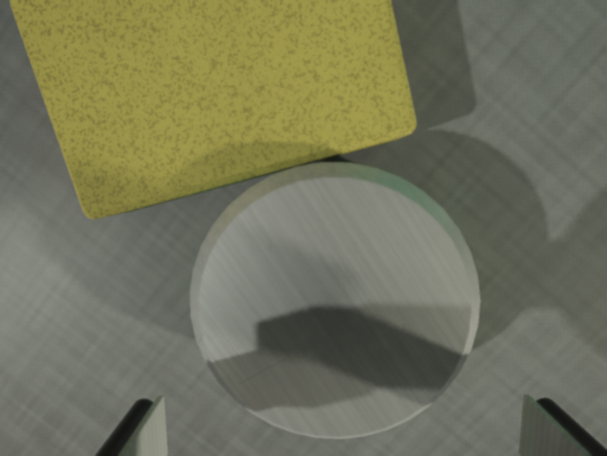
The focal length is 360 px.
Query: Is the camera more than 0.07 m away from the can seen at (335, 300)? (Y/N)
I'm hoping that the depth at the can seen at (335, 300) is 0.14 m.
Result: Y.
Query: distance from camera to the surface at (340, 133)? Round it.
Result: Looks like 0.1 m.
